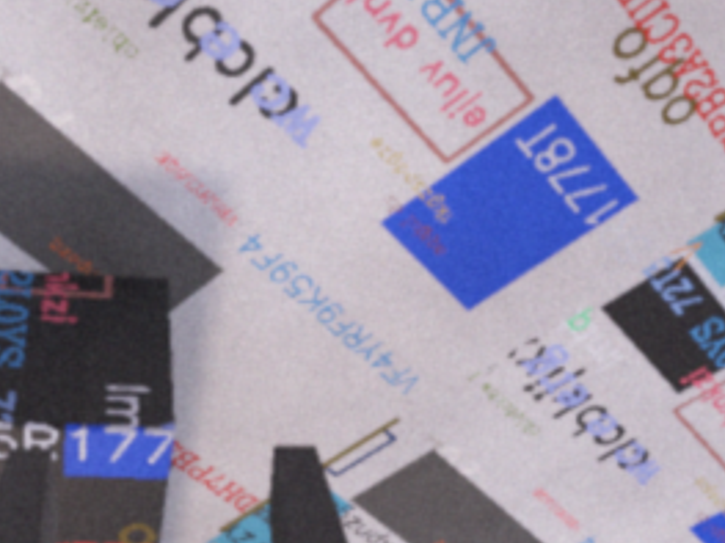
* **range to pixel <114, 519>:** 246 mm
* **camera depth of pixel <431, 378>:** 313 mm
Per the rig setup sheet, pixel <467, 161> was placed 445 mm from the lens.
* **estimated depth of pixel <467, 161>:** 445 mm
